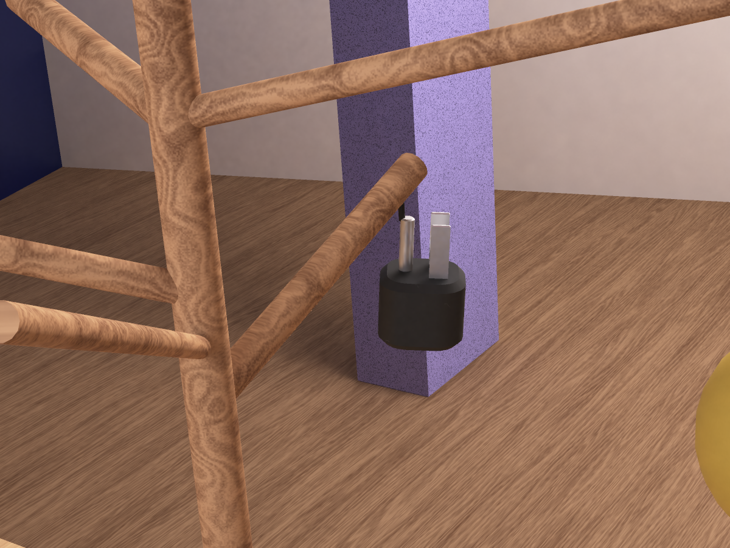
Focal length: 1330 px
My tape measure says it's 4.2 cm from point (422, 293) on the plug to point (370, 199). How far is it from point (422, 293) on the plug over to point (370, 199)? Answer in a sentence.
It comes to 4.2 cm.
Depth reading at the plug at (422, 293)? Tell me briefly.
50.2 cm.
